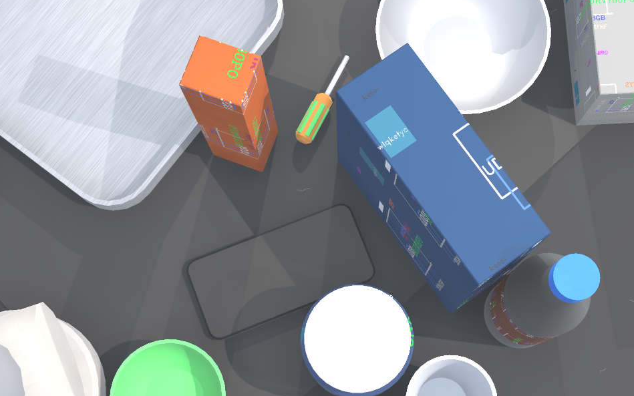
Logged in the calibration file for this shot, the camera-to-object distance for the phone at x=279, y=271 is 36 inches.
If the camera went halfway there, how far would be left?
18 inches.
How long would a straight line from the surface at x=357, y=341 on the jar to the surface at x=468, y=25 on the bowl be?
12.7 inches.
